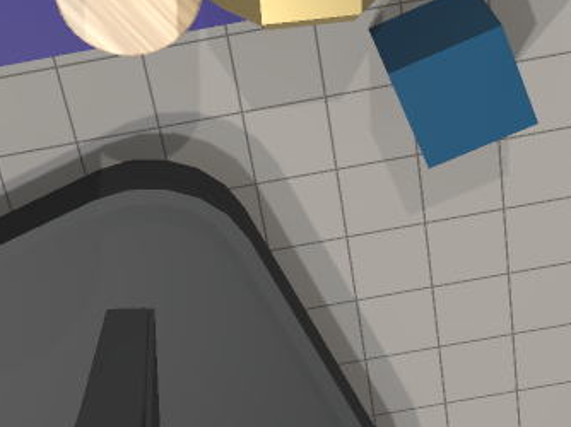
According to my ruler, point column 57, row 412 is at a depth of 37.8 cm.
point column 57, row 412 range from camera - 37.8 cm
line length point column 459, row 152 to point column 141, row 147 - 9.4 cm
